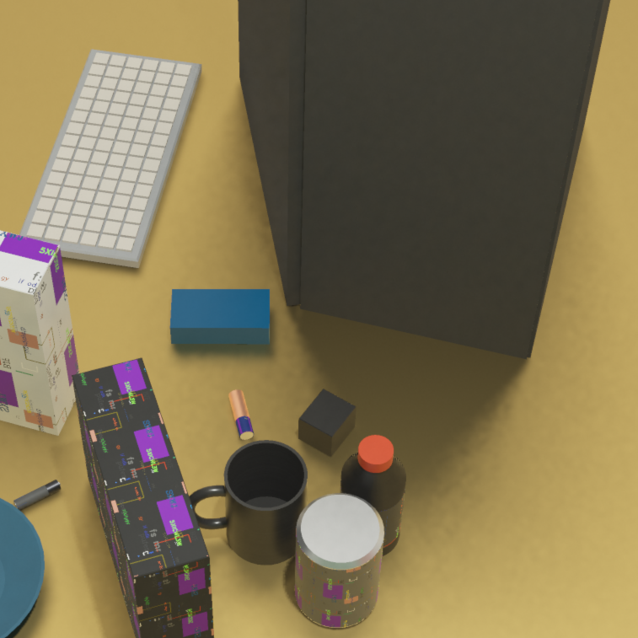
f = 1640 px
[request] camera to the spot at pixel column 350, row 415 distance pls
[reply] The camera is separated from the spot at pixel column 350, row 415 by 1.54 metres.
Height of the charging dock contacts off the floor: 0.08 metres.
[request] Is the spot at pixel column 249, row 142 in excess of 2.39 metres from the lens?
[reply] no
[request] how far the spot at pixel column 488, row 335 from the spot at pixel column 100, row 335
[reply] Measured point to point, the spot at pixel column 488, row 335 and the spot at pixel column 100, row 335 are 0.38 metres apart.
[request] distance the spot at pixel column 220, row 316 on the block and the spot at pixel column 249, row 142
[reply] The direct distance between the spot at pixel column 220, row 316 on the block and the spot at pixel column 249, row 142 works out to 0.27 metres.
